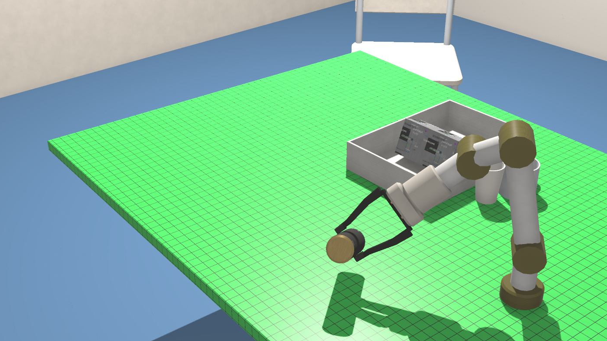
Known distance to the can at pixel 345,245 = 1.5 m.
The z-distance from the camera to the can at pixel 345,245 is 1.5 m.
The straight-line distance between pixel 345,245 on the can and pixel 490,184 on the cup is 0.5 m.
